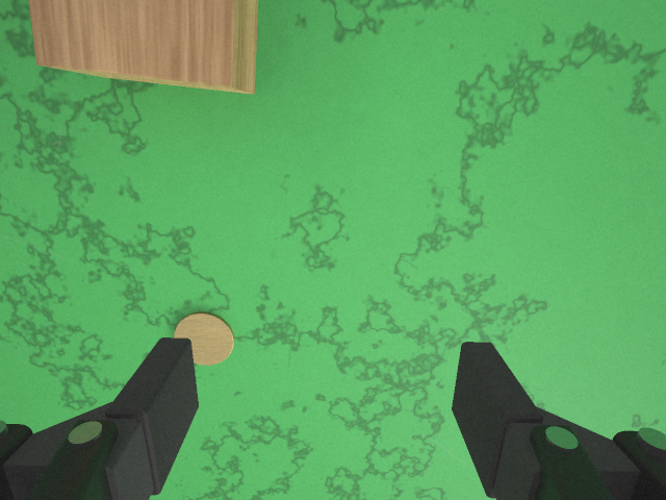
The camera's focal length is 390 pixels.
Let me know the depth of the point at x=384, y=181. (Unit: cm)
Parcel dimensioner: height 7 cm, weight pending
13
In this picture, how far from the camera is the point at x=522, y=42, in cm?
12
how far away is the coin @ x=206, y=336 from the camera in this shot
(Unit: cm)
15
